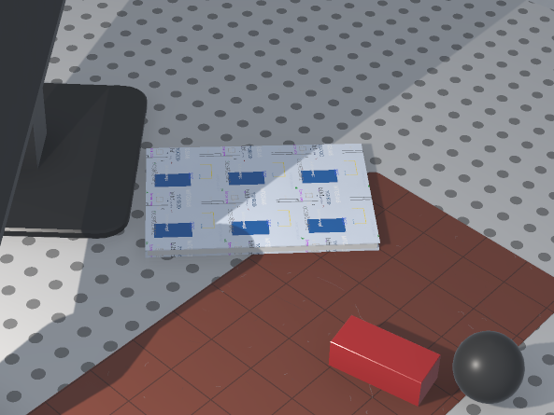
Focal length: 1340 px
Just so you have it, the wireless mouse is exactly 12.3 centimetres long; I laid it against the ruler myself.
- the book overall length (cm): 20.6
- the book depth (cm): 122.8
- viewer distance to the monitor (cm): 103.5
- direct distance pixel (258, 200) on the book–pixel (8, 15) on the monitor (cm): 30.8
